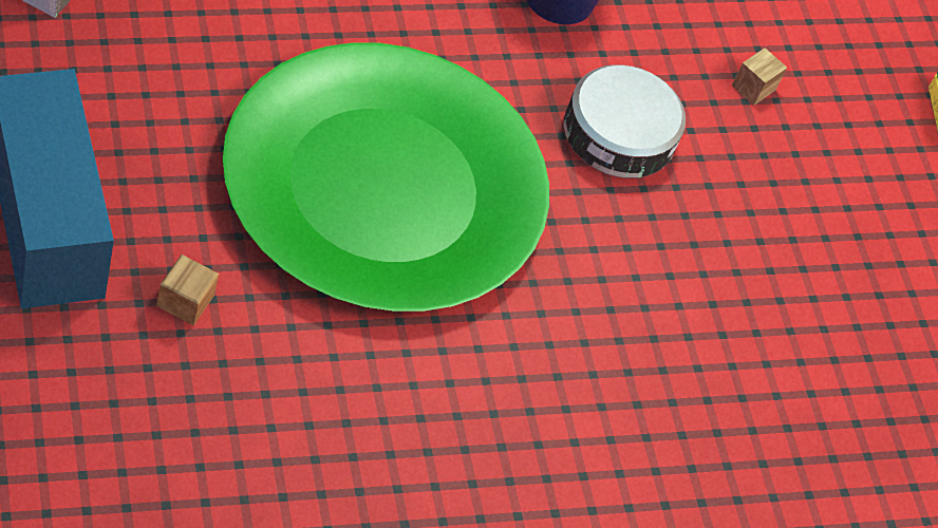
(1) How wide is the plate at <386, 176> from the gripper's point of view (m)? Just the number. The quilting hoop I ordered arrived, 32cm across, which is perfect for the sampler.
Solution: 0.23
